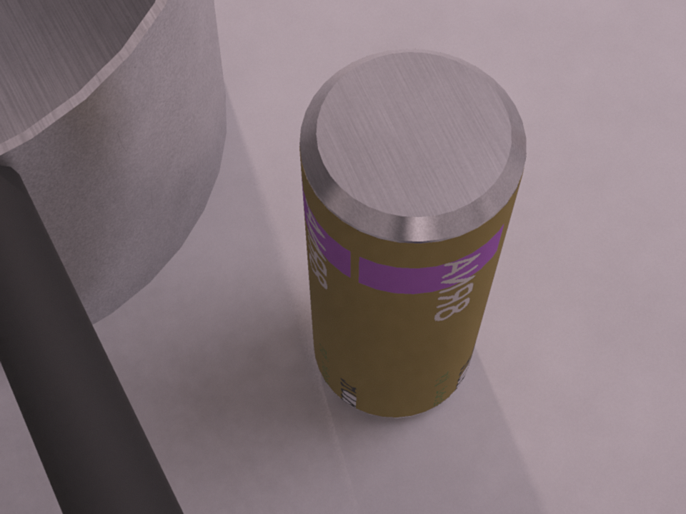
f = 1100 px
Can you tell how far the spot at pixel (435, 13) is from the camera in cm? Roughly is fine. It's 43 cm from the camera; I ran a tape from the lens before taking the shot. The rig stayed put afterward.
43
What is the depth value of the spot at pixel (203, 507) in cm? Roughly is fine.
34
